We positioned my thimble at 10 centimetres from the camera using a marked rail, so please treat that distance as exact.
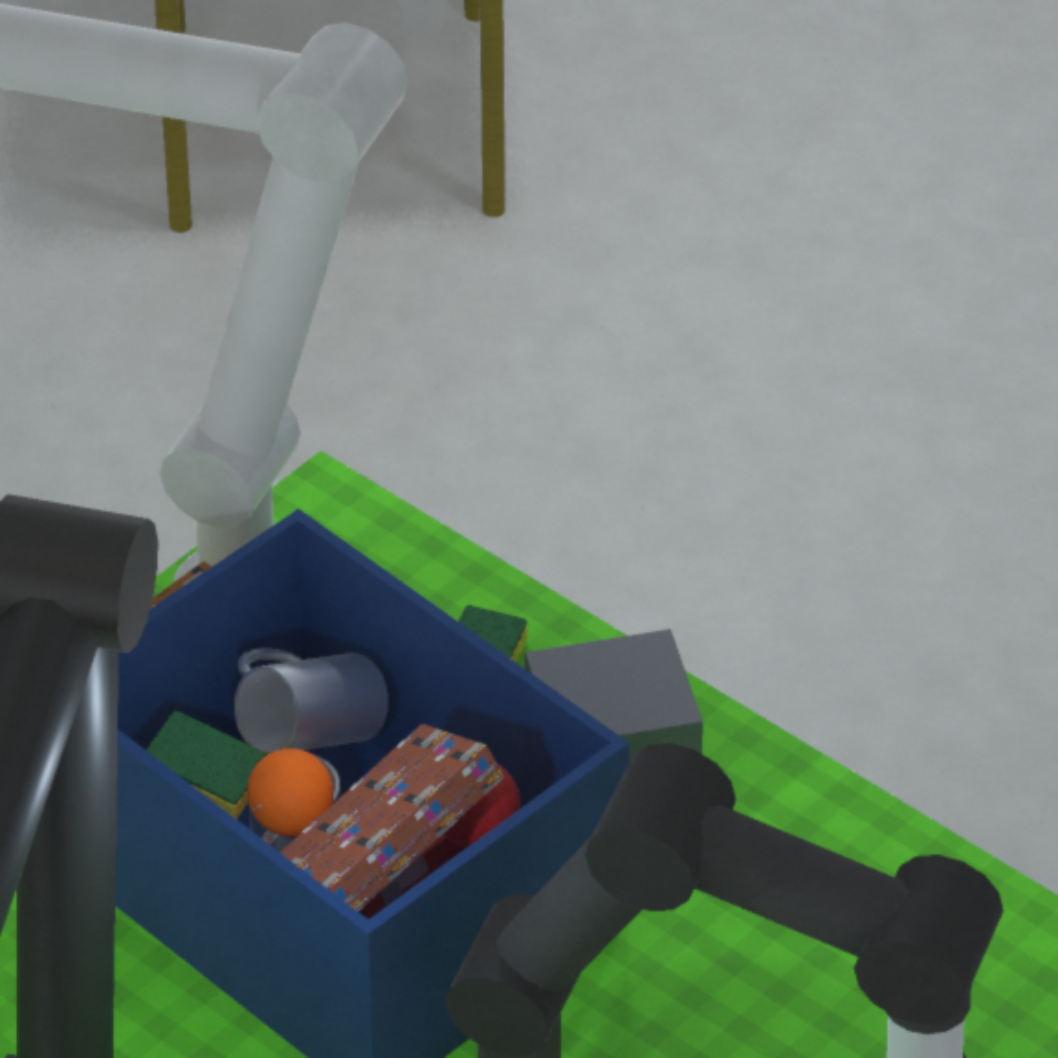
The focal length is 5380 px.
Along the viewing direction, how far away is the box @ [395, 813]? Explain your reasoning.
True size ≈ 18.1 cm
Edge pixels: (319, 881), (474, 740)
Size in pixels = √((474 − 319)² + (881 − 740)²) = 210 px
Depth = focal length × true size ÷ size in pixels = 5380 × 18.1 ÷ 210 = 463.7 cm
